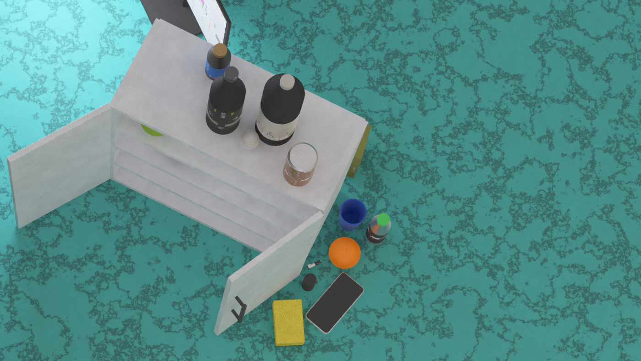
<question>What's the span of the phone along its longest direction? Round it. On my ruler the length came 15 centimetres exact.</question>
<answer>15 centimetres.</answer>
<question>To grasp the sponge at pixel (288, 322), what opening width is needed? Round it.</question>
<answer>About 7 centimetres.</answer>
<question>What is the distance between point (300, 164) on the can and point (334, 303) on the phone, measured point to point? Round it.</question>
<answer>About 70 centimetres.</answer>
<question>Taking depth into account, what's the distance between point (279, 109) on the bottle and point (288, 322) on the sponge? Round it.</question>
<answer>About 82 centimetres.</answer>
